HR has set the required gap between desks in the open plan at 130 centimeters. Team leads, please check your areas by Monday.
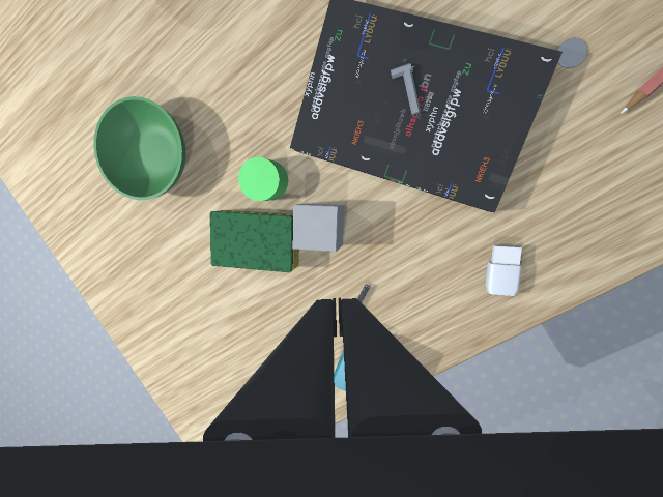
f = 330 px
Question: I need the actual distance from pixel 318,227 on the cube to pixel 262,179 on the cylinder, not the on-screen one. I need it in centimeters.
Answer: Approximately 7.2 centimeters

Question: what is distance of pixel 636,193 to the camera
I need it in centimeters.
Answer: Approximately 28.4 centimeters

